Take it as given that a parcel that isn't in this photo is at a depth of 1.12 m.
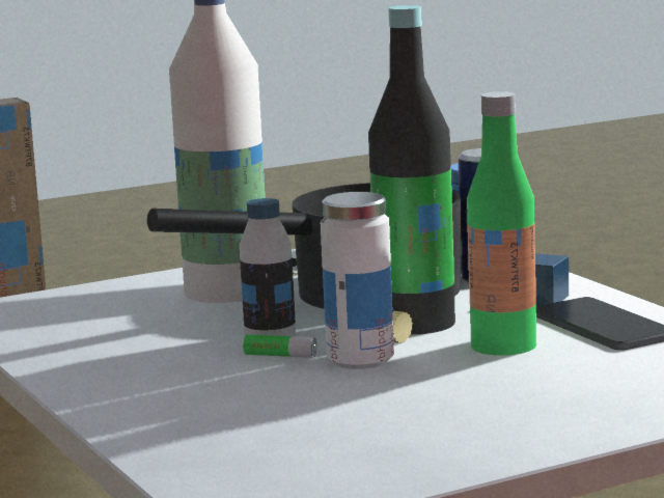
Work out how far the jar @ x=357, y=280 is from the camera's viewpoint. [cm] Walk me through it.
Physical size ≈ 6.0 cm
Edges: (322, 281), (391, 279)
Apparent size = √((391 - 322)² + (281 - 279)²) = 69 px
Focal length ≈ 1770 px
Depth = focal length · physical size / apparent size = 1770 · 6.0 / 69 = 153.9 cm
